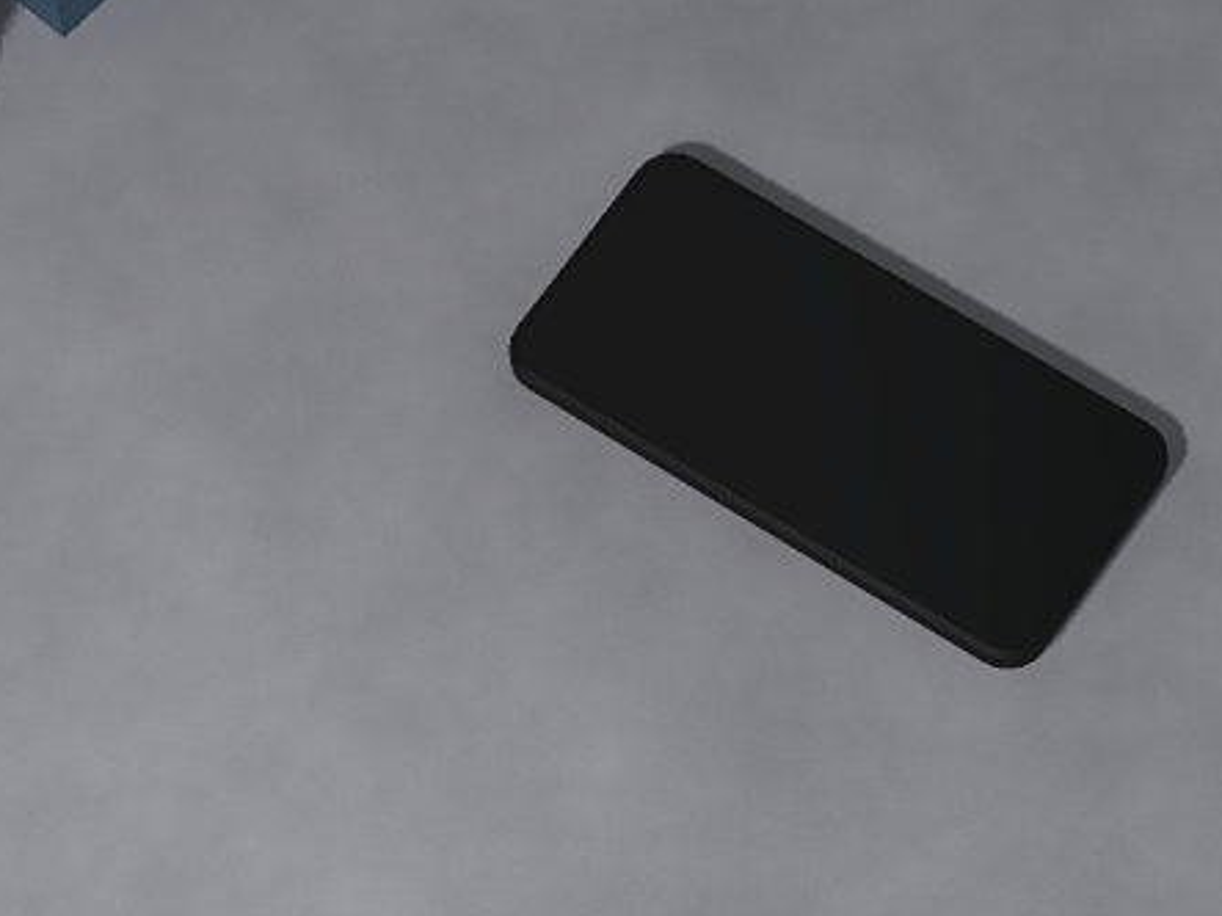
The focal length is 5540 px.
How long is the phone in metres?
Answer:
0.14 meters.
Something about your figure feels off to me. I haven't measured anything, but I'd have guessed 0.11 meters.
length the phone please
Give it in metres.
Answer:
0.14 meters.
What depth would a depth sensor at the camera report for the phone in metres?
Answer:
1.26 meters.
